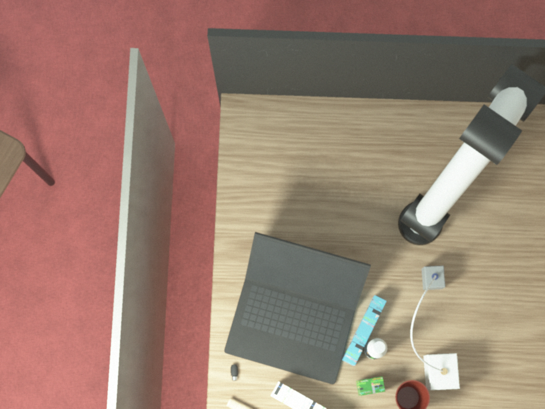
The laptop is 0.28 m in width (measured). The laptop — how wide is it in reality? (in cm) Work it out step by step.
Physical size = 28.0 cm, as given
No estimate is needed, so the answer is 28.0 cm.
